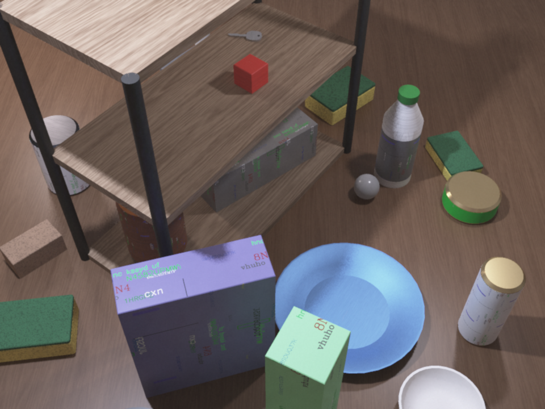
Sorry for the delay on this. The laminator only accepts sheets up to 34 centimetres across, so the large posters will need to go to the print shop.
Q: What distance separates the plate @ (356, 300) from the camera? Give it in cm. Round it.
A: 90
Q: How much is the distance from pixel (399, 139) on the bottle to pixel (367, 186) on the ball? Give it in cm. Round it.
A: 9
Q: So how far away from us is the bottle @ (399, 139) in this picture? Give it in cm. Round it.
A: 97
